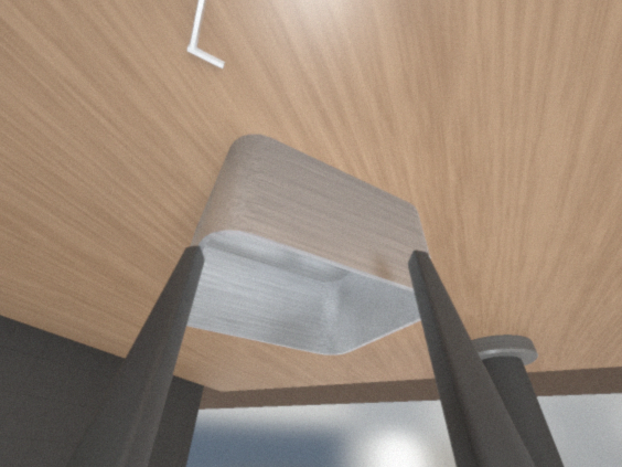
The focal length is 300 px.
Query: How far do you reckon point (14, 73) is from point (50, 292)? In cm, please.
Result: around 27.6 cm
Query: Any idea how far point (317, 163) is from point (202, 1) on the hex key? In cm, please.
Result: around 9.1 cm
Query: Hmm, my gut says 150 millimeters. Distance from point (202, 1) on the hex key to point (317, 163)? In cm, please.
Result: around 9.1 cm
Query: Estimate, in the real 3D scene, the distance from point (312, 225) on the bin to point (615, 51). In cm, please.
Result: around 15.1 cm
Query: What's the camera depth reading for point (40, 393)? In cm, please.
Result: around 45.5 cm
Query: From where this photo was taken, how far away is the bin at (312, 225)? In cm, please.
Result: around 14.5 cm
